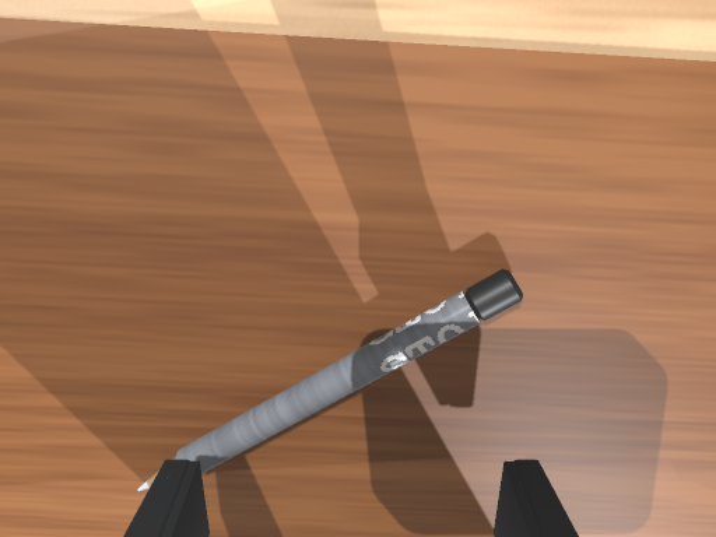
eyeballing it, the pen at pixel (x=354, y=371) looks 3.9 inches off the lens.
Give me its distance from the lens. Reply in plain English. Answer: Its depth is about 4.5 inches.
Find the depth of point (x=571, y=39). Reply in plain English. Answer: It's 3.8 inches away.
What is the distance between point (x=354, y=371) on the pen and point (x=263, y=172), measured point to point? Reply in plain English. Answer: roughly 1.8 inches
